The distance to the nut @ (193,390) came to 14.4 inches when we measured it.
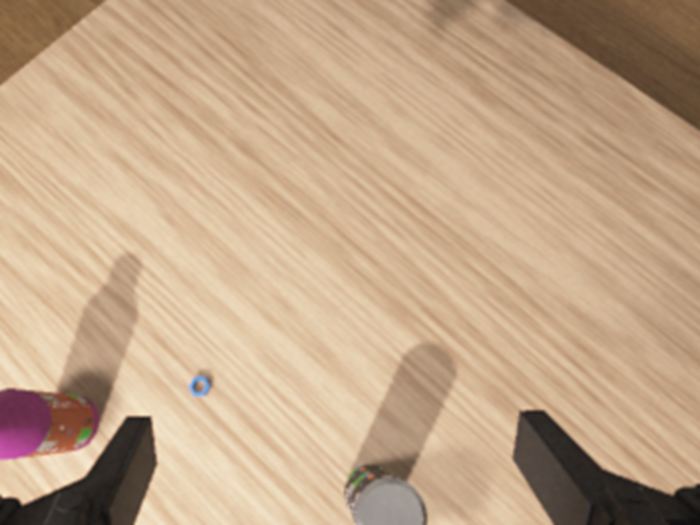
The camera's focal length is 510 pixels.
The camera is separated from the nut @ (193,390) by 14.4 inches.
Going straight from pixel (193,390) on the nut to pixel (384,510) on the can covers 6.7 inches.
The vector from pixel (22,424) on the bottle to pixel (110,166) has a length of 9.3 inches.
